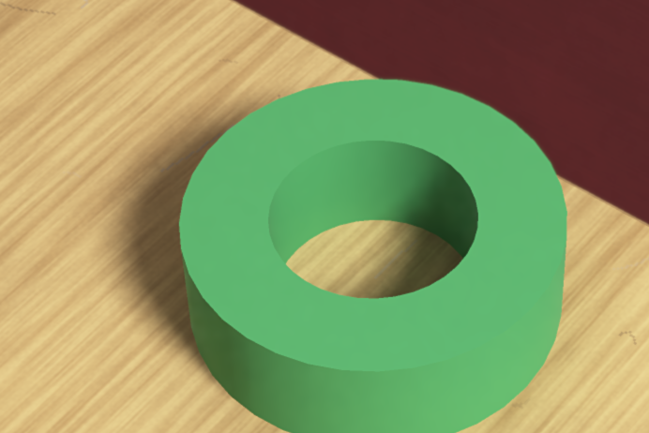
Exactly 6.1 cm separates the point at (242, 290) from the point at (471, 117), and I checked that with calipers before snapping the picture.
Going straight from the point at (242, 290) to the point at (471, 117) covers 6.1 cm.
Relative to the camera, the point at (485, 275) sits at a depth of 41.3 cm.
